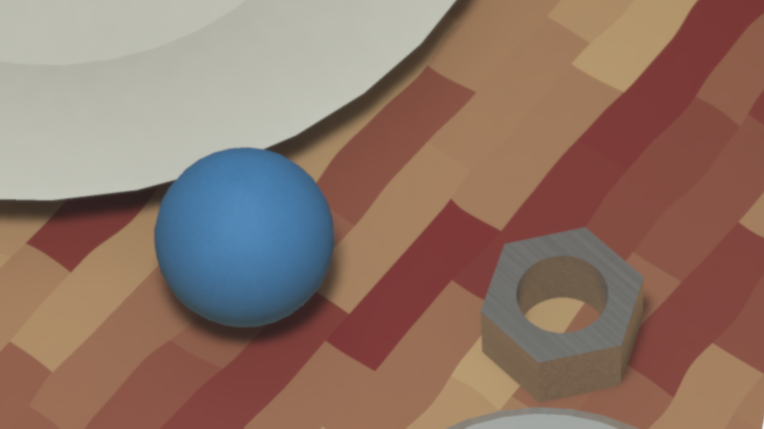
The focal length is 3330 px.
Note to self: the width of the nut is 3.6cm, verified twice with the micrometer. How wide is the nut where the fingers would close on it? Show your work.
Real span ~ 3.6 cm, as given
There's nothing to calculate: the width is 3.6 cm.
